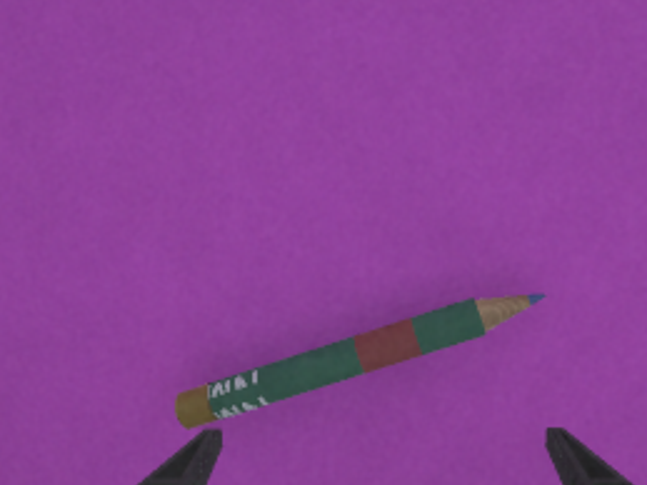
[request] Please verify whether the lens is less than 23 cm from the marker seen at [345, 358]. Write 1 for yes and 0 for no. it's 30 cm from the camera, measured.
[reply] 0
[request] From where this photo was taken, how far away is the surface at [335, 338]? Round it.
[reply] 32 cm
